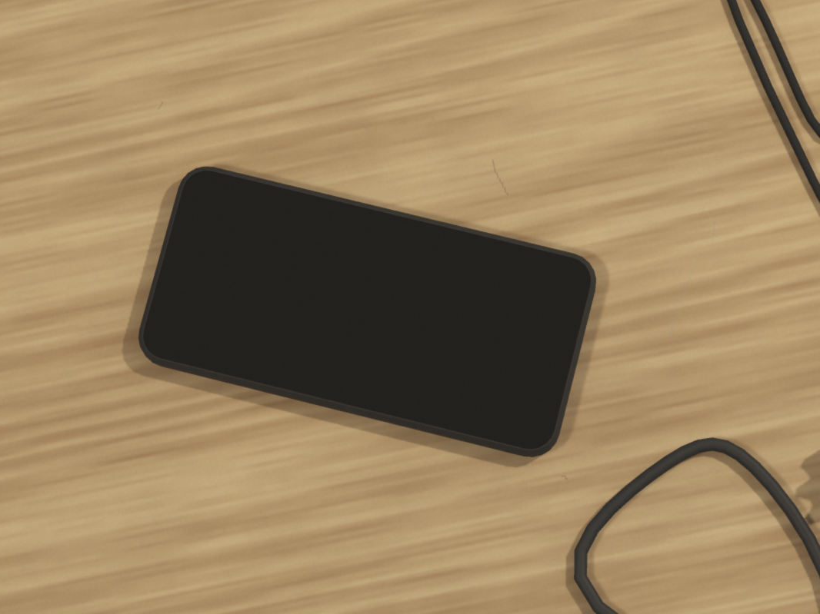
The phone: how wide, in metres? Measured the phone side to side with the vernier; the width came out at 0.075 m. The width across the phone works out to 0.075 m.
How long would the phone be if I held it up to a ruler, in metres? The overall length of the phone works out to 0.155 m.
